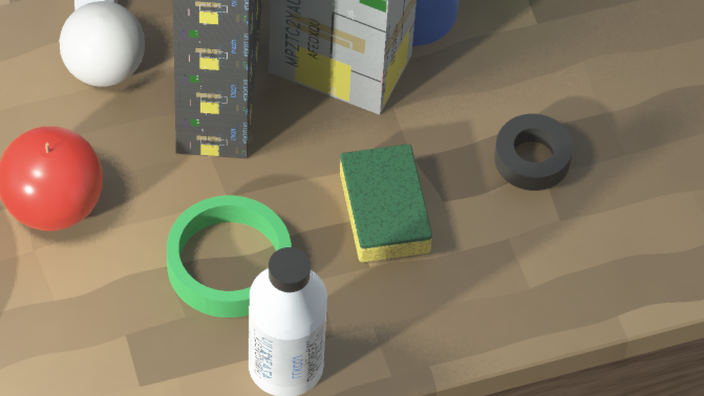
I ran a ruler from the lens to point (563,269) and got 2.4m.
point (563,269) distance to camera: 2.4m
